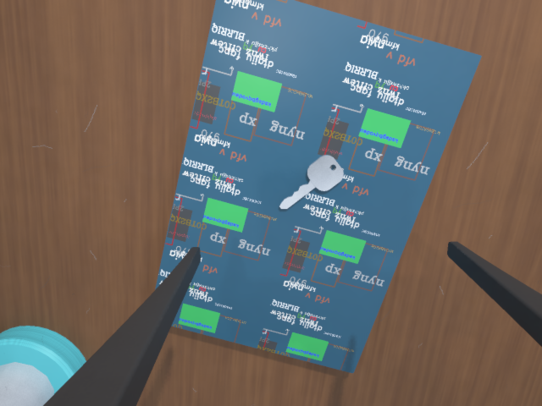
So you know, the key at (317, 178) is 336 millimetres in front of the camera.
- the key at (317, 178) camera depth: 336 millimetres
